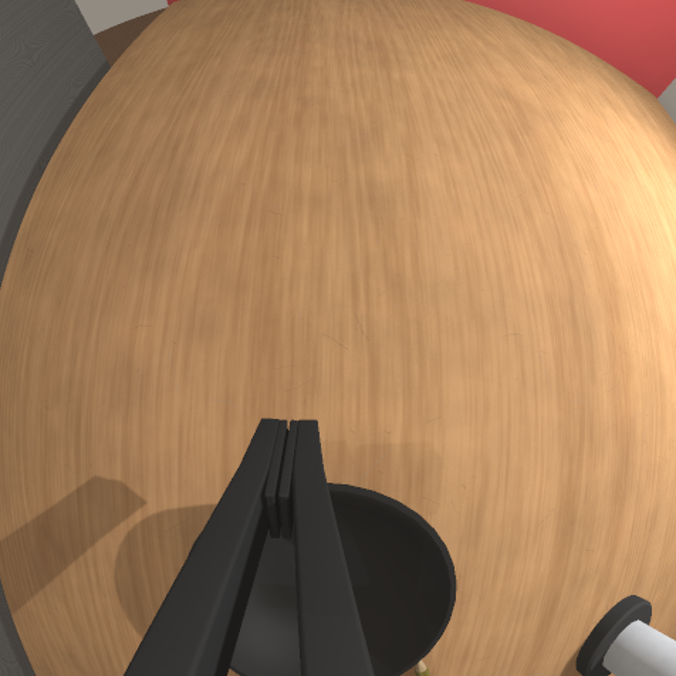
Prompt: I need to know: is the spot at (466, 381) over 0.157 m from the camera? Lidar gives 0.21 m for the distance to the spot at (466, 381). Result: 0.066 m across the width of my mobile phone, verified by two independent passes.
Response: yep

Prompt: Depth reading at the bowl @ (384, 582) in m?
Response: approximately 0.169 m

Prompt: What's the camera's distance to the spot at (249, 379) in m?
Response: approximately 0.204 m

